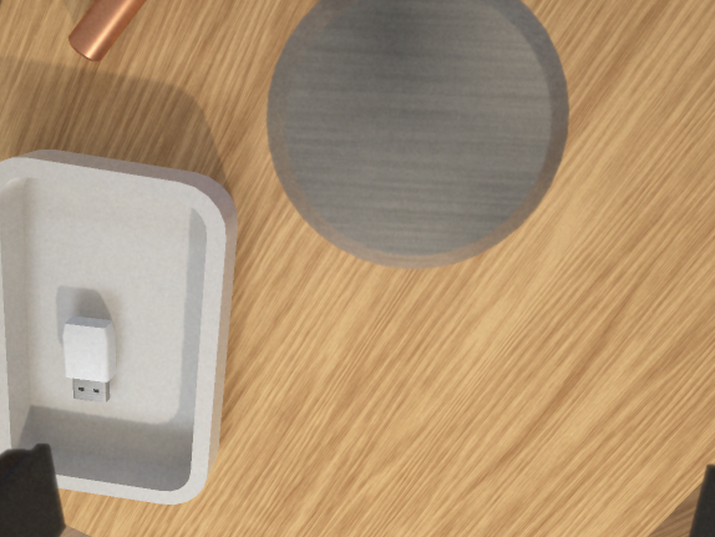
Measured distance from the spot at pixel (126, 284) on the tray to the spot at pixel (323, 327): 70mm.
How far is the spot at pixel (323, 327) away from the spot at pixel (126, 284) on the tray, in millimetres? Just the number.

70

